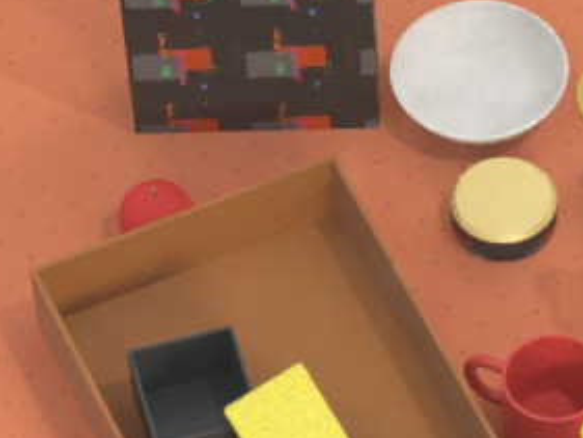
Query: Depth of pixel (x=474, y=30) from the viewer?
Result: Around 4.11 m
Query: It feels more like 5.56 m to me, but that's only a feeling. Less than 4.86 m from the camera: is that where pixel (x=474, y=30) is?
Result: Yep
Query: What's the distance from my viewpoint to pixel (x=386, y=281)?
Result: Around 3.95 m
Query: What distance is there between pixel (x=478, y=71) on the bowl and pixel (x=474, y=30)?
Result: Around 0.03 m
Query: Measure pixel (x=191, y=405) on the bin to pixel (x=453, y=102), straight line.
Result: Around 0.36 m
